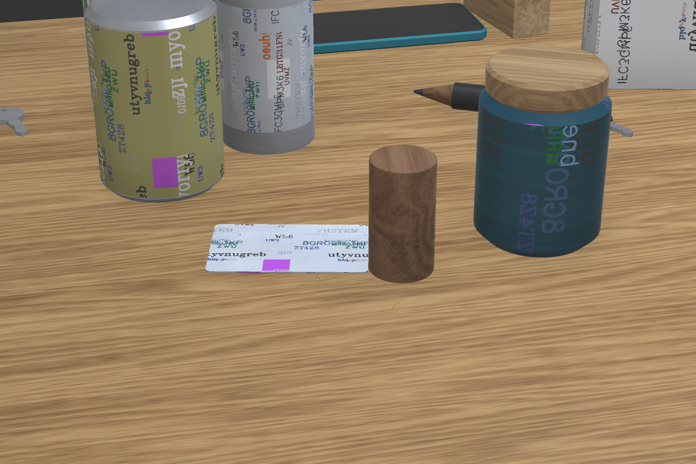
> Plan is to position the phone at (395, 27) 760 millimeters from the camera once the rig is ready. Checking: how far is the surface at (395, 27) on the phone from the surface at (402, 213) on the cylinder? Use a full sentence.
The 3D distance between the surface at (395, 27) on the phone and the surface at (402, 213) on the cylinder comes to 375 millimeters.
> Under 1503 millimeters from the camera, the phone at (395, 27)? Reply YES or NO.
YES
